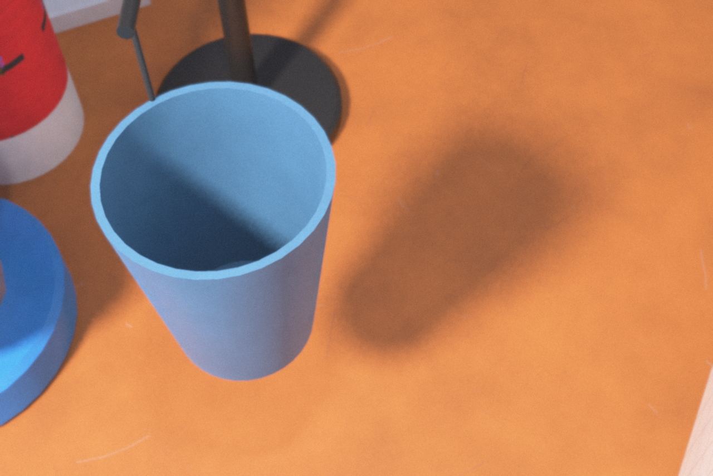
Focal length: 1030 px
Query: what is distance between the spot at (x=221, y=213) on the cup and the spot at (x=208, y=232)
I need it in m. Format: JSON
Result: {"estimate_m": 0.011}
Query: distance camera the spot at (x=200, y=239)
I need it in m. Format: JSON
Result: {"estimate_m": 0.419}
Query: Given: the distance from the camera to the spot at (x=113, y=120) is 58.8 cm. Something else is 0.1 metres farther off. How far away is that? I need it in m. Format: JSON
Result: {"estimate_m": 0.688}
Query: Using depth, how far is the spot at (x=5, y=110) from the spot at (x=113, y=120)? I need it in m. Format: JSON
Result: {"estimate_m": 0.079}
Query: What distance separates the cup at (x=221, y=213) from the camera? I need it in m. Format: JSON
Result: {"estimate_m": 0.377}
